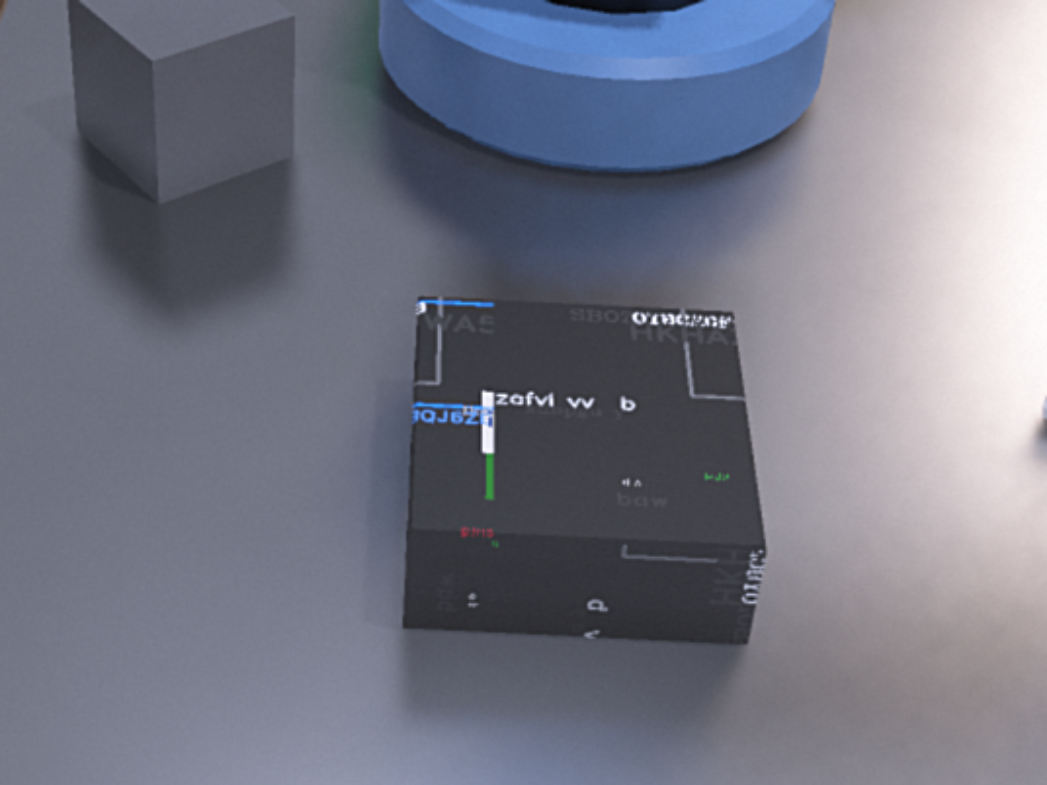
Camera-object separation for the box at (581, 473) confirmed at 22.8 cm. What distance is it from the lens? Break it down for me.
Depth = 22.8 cm, as given
There's nothing to calculate: the depth is 22.8 cm.
